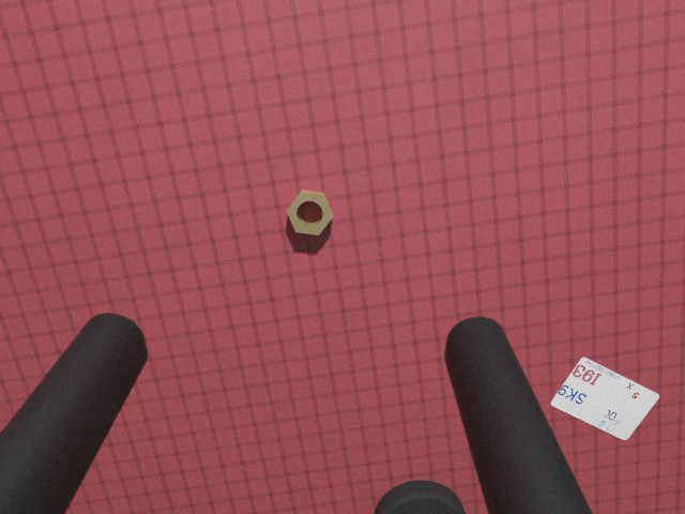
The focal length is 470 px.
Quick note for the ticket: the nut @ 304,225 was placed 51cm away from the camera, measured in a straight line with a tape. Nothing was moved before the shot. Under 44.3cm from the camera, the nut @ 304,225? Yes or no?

No.

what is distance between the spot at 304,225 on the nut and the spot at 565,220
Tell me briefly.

It comes to 29.7cm.

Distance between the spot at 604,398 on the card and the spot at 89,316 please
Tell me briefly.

I get 64.2cm.

